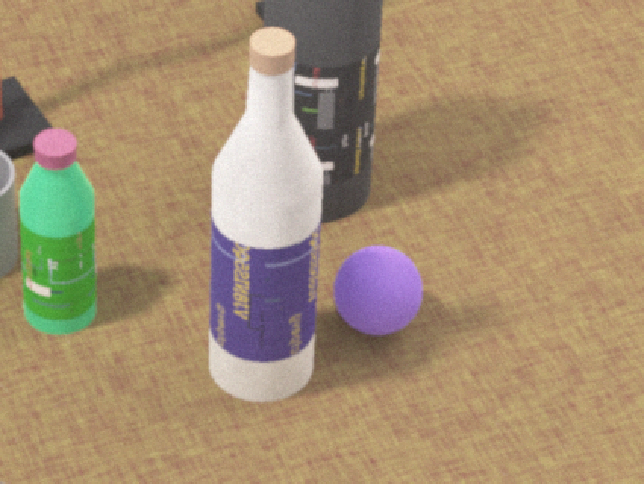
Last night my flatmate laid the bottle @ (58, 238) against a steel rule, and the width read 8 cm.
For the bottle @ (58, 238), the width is 8 cm.
